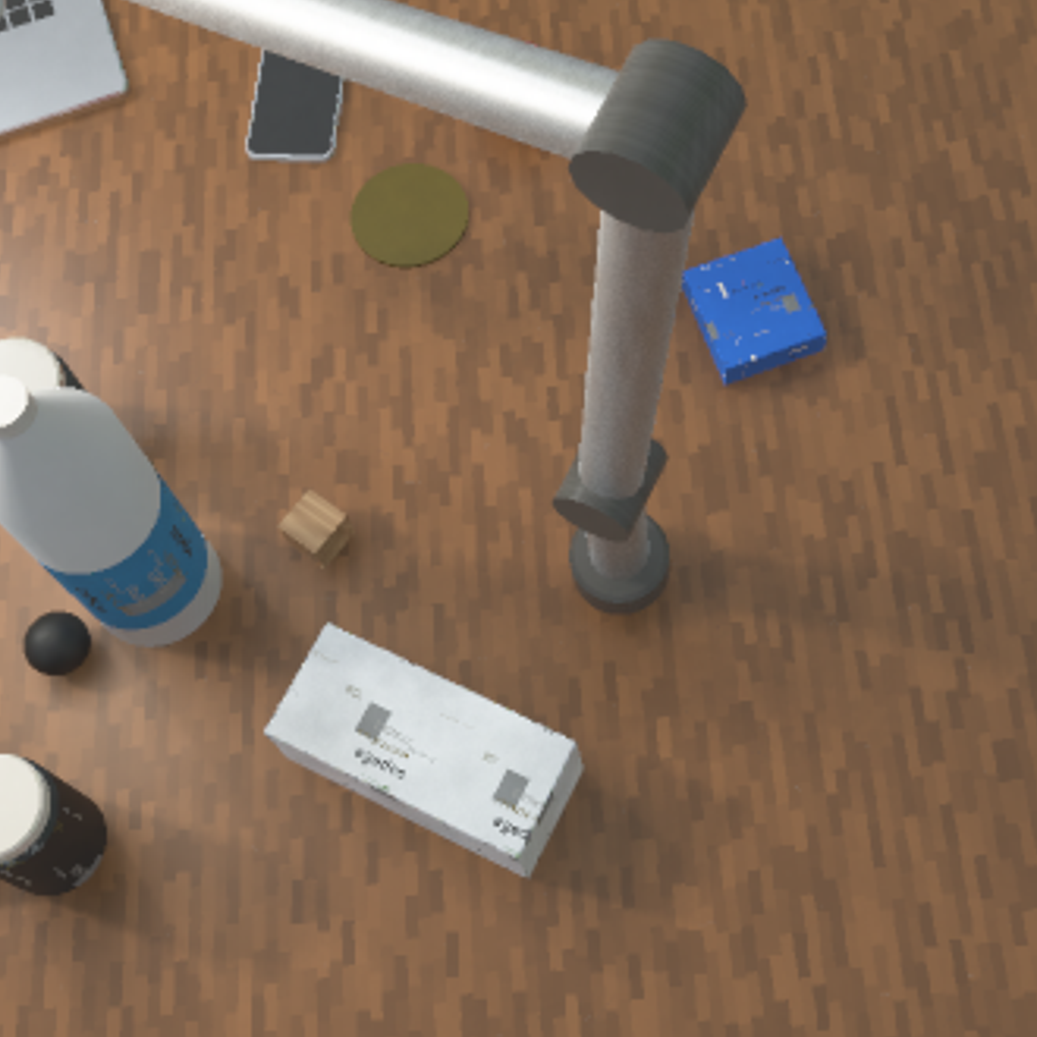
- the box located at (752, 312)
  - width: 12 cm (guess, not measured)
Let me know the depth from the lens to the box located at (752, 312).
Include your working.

Real size ≈ 7.9 cm
Edge pixels: (705, 332), (803, 289)
Size in pixels = √((803 - 705)² + (332 - 289)²) = 107 px
Focal length ≈ 1770 px
Depth = focal length · real size / size in pixels = 1770 · 7.9 / 107 = 130.7 cm
